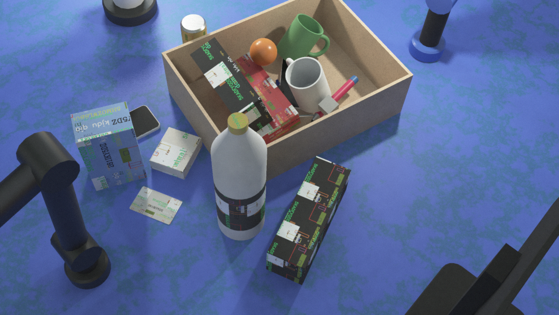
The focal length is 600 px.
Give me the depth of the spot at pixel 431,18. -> approximately 1.281 metres
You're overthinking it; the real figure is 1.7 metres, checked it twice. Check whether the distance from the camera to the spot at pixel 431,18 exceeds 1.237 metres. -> yes
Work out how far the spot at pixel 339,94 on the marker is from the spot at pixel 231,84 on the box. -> approximately 0.321 metres
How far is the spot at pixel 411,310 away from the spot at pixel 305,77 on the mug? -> approximately 0.666 metres
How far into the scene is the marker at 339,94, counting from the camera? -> approximately 1.653 metres
